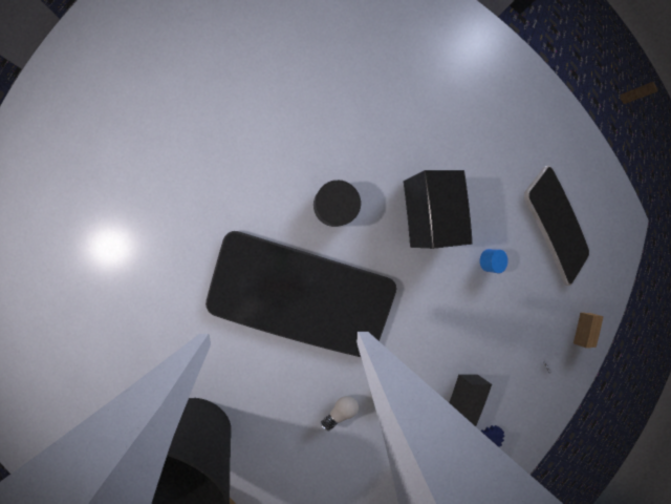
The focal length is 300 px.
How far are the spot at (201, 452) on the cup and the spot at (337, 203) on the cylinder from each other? around 0.217 metres
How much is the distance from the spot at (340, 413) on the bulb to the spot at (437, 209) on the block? around 0.195 metres
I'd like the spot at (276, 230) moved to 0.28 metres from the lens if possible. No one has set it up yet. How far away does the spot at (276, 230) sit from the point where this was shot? around 0.255 metres
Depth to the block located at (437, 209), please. around 0.229 metres
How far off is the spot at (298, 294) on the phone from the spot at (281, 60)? around 0.221 metres
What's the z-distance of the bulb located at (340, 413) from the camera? around 0.25 metres
